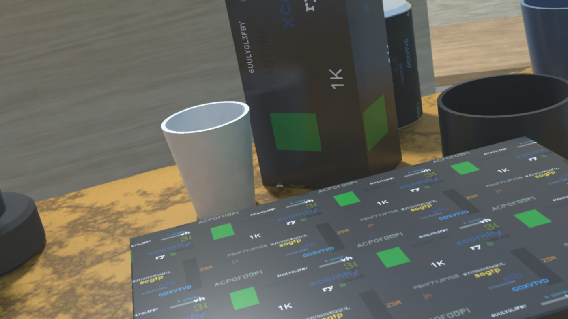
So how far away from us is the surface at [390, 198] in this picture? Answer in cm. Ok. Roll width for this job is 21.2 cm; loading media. 36.2 cm.
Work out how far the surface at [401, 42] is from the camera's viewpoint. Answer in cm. 60.9 cm.
